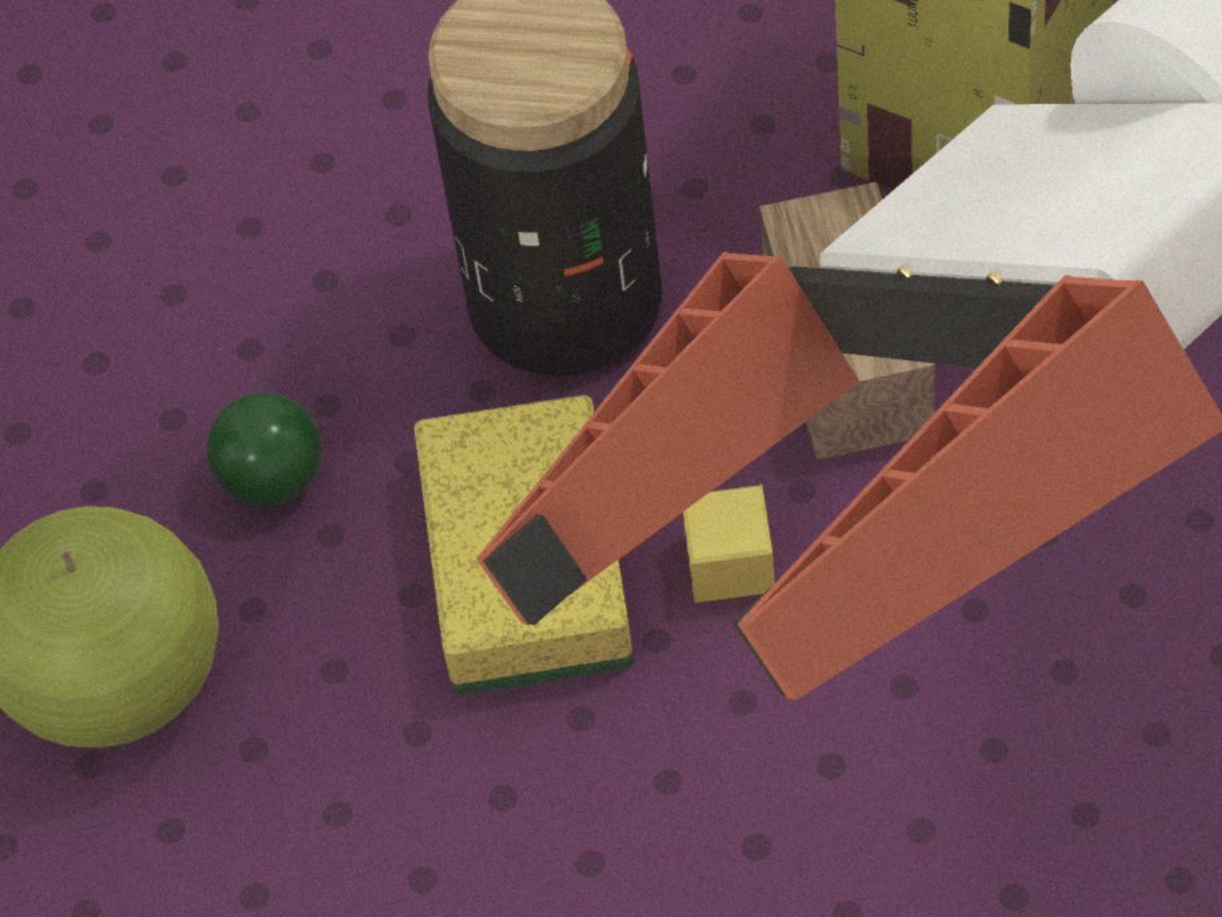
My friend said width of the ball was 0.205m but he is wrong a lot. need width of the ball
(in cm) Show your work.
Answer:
Distance from the camera ≈ 111.0 cm
Endpoints: (206, 449), (320, 449)
Span in the image = 320 − 206 = 114 px
Focal length ≈ 3520 px
Real span = distance from the camera × span in the image ÷ focal length = 111.0 × 114 ÷ 3520 = 3.6 cm
